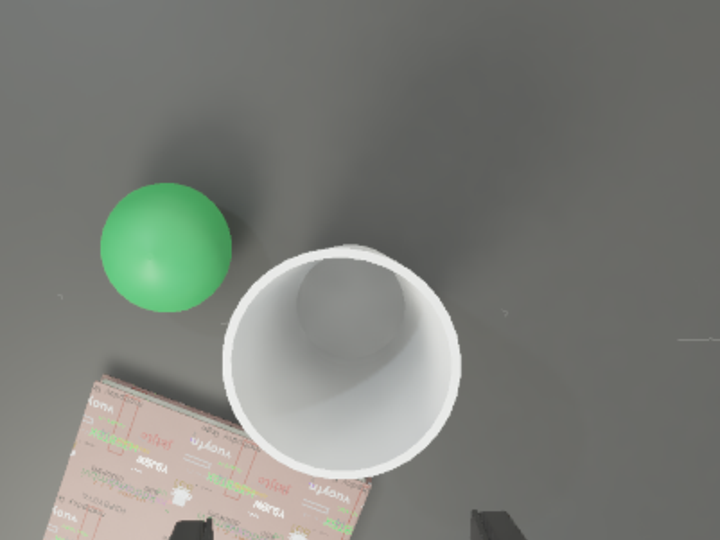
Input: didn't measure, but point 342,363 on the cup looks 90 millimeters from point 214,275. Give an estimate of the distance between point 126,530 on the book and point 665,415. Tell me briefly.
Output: The straight-line distance between point 126,530 on the book and point 665,415 is 263 millimeters.
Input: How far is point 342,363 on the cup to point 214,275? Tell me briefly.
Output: As the crow flies, point 342,363 on the cup to point 214,275 is 75 millimeters.
